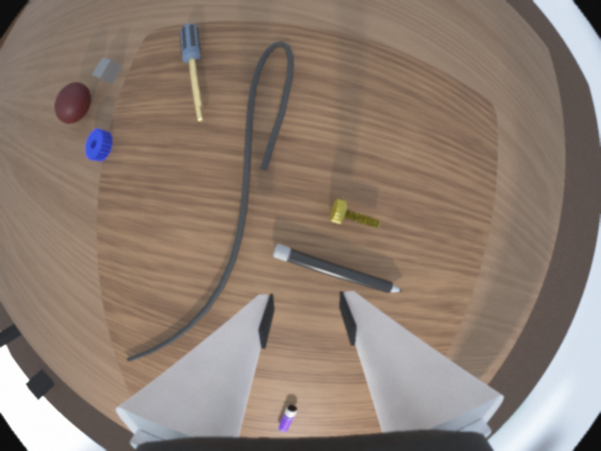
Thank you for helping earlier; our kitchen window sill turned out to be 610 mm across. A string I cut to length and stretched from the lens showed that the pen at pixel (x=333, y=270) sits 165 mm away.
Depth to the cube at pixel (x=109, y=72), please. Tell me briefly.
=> 127 mm from the camera.
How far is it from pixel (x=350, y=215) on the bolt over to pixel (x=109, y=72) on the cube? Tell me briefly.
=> It comes to 286 mm.
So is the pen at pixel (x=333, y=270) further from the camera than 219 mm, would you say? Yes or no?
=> No.
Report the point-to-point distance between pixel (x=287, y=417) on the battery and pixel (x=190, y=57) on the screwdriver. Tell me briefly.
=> Straight line: 379 mm.
